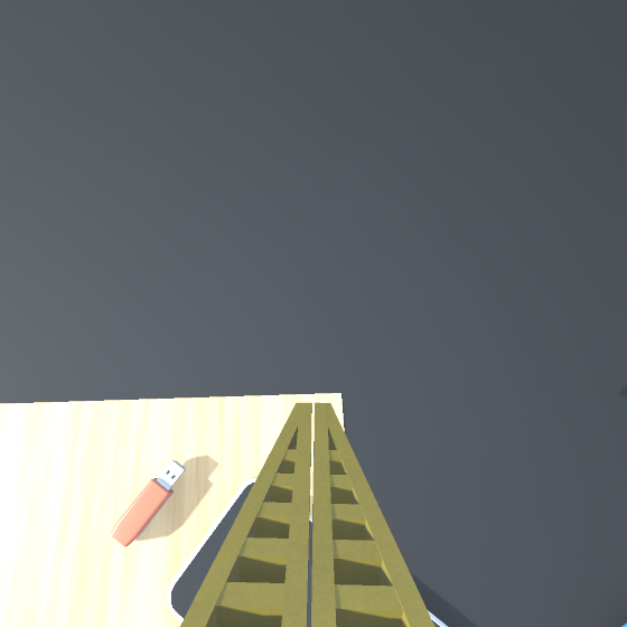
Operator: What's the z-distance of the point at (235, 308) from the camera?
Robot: 0.243 m
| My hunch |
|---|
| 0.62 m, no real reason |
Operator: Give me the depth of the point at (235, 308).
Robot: 0.243 m
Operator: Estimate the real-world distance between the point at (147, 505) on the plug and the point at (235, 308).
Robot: 0.116 m
